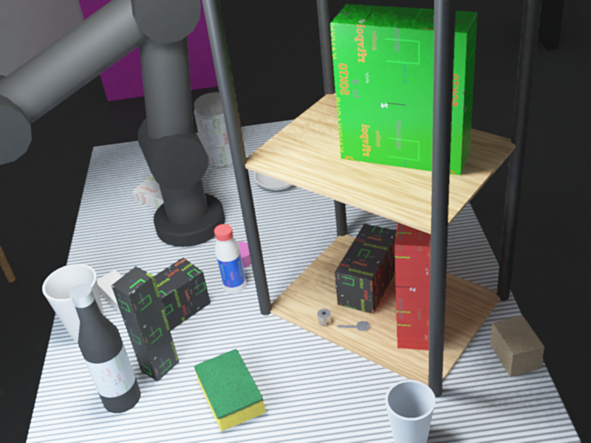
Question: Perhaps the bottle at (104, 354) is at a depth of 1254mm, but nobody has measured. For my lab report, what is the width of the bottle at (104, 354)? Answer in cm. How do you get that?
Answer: Distance ≈ 106.1 cm
Opposite edges: (83, 355), (122, 340)
Span in the image = √((122 − 83)² + (355 − 340)²) = 42 px
Focal length ≈ 740 px
Actual span = distance × span in the image / focal length = 106.1 × 42 / 740 = 6.0 cm
